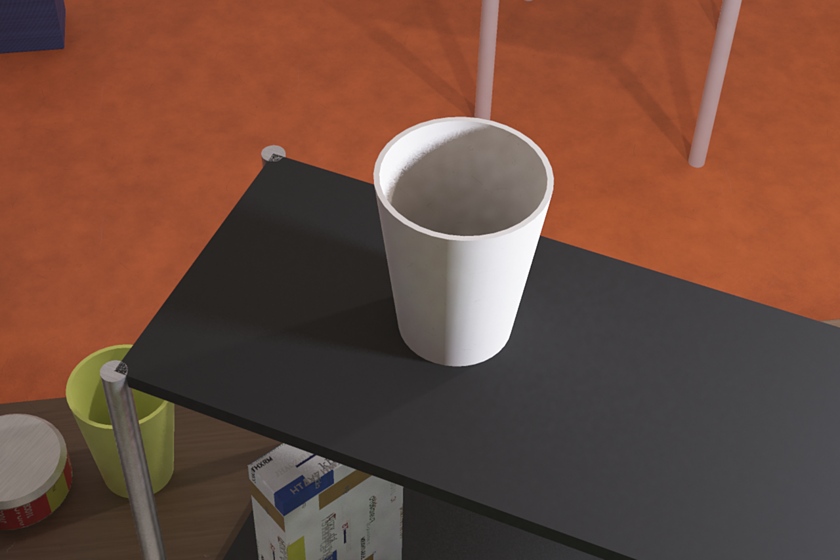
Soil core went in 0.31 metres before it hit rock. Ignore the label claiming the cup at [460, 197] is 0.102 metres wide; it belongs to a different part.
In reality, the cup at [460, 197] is 0.079 metres wide.
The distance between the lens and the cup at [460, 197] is 0.753 metres.
